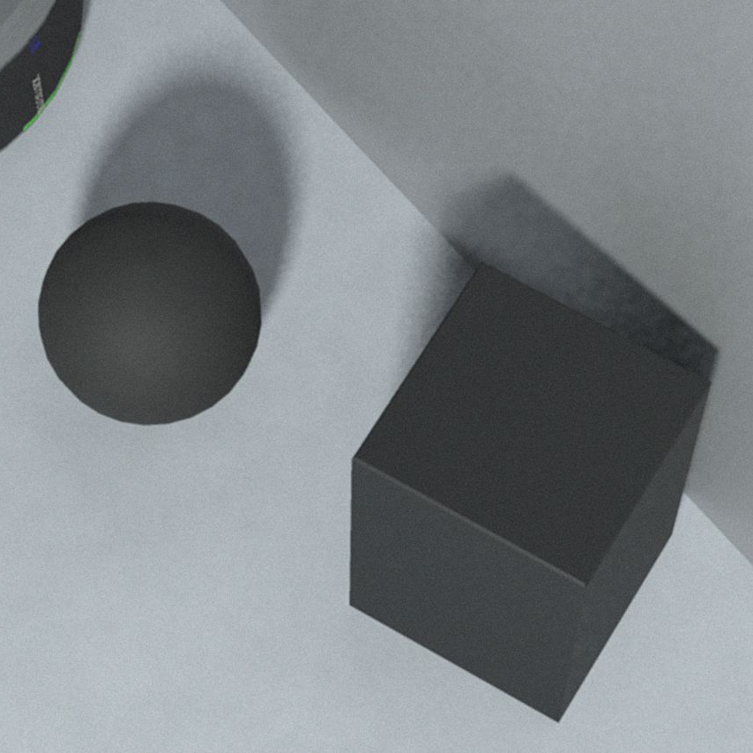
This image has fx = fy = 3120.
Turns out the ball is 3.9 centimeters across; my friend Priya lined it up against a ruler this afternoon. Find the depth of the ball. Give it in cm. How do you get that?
Actual span = 3.9 cm (given)
Endpoints: (38, 320), (260, 306)
Apparent span = √((260 - 38)² + (320 - 306)²) = 222 px
Distance = focal length × actual span / apparent span = 3120 × 3.9 / 222 = 54.8 cm
